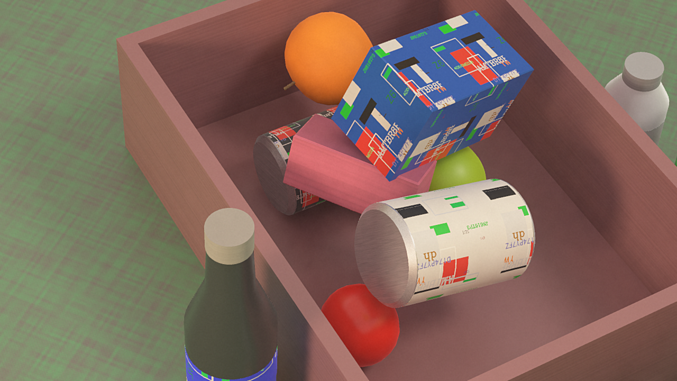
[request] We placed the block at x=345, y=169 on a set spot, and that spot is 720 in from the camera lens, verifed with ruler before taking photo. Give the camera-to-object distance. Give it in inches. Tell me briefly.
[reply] It looks closer to 46.4 in, so I'd double-check that 720 in.
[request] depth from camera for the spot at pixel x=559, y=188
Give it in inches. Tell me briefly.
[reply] Estimated at 51.6 in.
